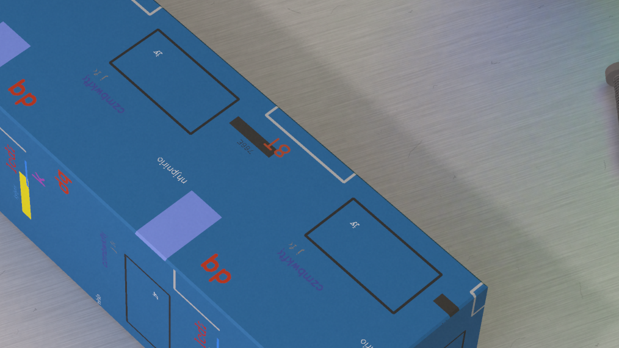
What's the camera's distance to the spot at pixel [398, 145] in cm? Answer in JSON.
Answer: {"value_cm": 93.7}
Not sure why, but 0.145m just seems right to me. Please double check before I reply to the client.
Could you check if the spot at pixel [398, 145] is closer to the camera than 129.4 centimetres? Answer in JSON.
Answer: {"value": true}
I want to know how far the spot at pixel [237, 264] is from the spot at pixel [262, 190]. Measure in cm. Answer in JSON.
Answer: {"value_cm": 3.1}
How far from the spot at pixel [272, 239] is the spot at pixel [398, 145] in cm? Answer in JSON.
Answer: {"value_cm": 12.3}
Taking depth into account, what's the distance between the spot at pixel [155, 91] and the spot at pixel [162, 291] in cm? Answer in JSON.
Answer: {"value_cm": 7.1}
